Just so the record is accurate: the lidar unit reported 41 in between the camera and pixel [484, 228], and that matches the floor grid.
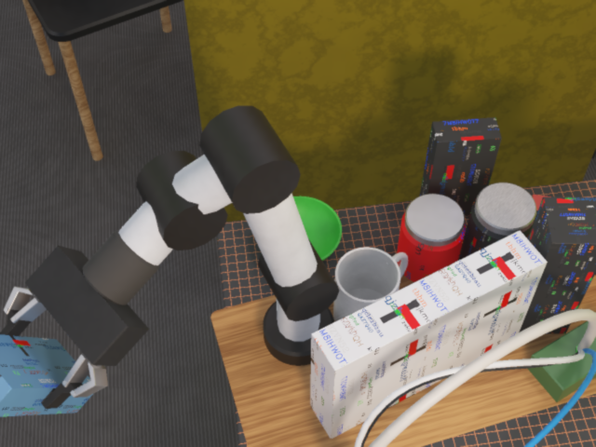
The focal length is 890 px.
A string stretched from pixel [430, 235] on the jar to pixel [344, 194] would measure 24 in.
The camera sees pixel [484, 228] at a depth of 41 in.
